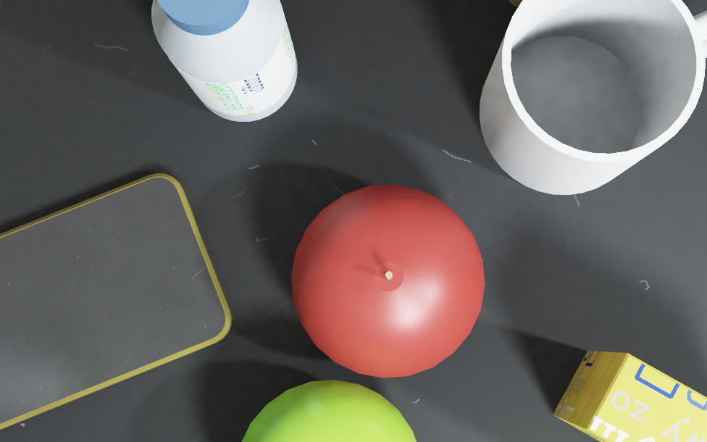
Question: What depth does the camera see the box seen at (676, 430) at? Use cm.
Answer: About 42.3 centimeters.

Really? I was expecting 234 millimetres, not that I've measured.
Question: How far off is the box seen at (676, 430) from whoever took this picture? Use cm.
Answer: About 42.3 centimeters.

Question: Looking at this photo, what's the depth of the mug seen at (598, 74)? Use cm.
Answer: About 51.7 centimeters.

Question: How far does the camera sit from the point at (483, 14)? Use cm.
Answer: About 52.4 centimeters.

